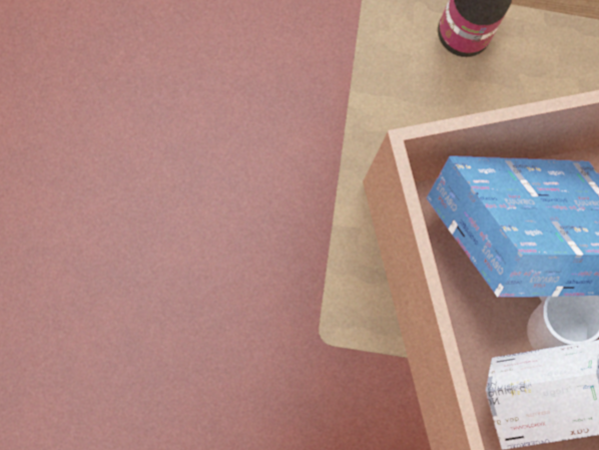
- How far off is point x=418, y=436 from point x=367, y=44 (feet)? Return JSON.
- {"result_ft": 3.1}
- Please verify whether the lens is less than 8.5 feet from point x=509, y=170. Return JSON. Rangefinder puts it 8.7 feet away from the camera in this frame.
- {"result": false}
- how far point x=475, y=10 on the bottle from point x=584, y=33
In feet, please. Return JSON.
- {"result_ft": 0.7}
